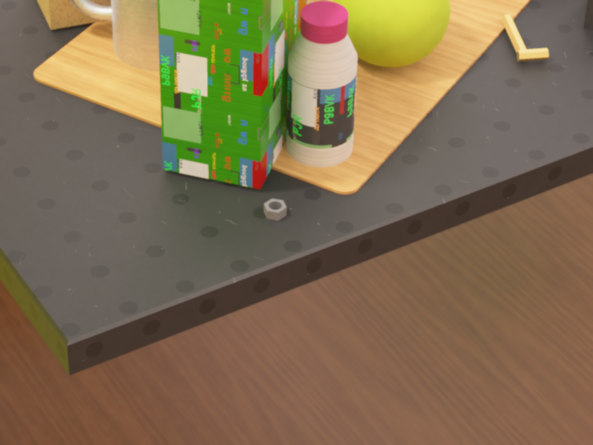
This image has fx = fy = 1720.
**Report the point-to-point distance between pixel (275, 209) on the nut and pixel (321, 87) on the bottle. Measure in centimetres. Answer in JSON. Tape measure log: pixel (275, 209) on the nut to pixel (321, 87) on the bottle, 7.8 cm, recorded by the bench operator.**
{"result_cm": 7.8}

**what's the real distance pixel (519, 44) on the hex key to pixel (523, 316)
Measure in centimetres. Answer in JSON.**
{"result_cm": 94}

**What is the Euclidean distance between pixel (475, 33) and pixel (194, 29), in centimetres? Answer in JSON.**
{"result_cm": 27.2}

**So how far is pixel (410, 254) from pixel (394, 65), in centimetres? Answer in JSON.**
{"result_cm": 103.2}

